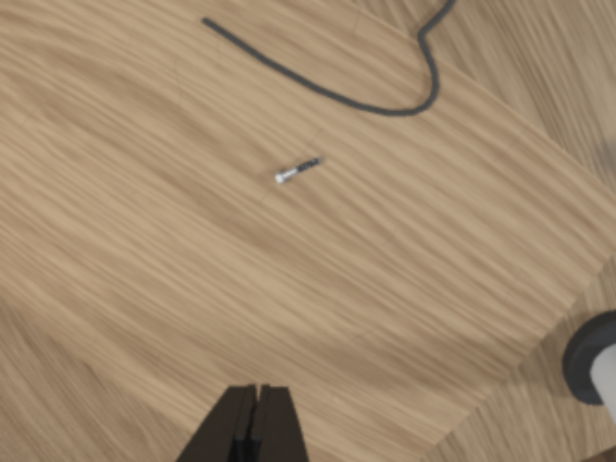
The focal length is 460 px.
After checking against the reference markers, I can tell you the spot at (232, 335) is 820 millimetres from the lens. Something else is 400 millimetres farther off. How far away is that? That would be 1220 millimetres.
